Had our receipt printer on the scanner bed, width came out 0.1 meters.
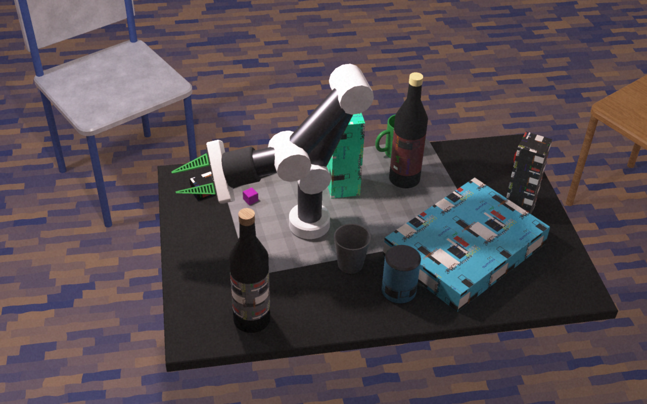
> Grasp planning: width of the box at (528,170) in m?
0.07
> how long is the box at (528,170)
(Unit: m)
0.18
